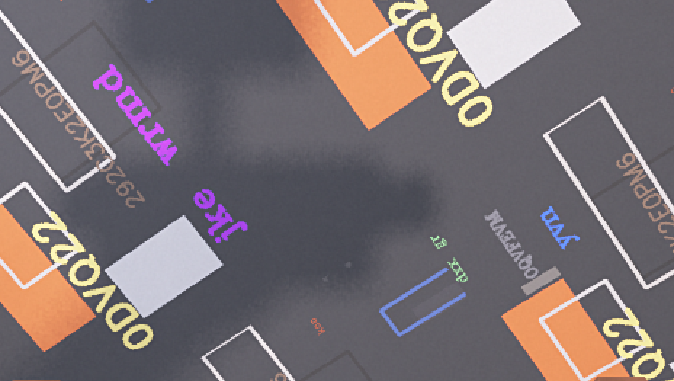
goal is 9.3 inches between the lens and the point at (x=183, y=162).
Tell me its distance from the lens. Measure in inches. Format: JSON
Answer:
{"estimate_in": 14}
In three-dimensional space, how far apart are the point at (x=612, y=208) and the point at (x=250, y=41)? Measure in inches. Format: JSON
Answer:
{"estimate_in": 6.7}
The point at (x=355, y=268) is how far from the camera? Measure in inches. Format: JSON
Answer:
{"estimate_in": 14.5}
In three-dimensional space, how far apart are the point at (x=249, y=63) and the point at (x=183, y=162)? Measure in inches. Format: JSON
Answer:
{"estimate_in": 2}
